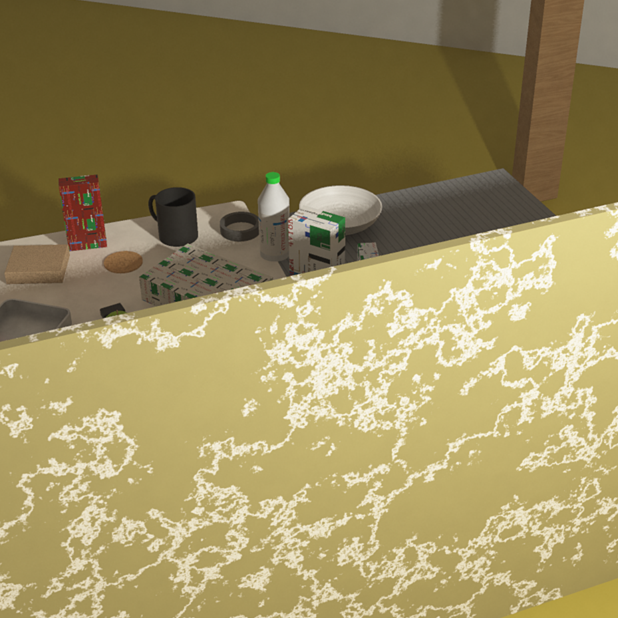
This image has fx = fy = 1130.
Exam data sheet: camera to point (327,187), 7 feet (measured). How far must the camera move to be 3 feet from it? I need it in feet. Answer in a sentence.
Going by the figure you gave, it's 4 feet.
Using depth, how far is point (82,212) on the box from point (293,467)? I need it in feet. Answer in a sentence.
I get 2 feet.
